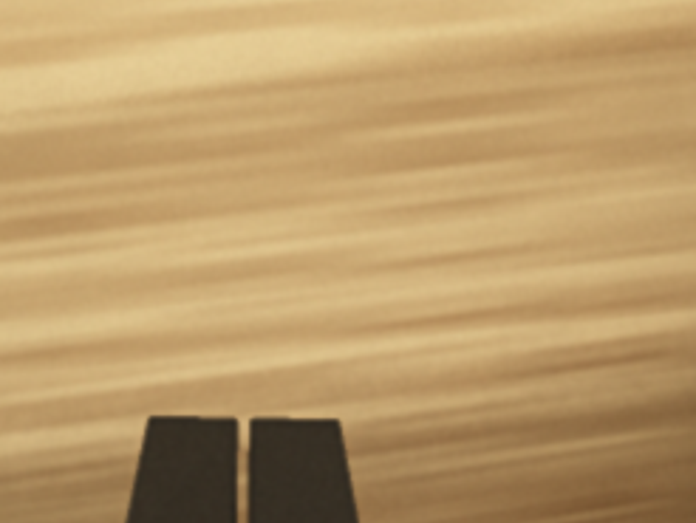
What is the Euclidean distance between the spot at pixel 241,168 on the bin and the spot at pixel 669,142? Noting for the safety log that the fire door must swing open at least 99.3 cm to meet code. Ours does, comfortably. 6.5 cm
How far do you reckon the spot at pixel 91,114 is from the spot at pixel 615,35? 7.4 cm
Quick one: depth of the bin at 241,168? 14.6 cm
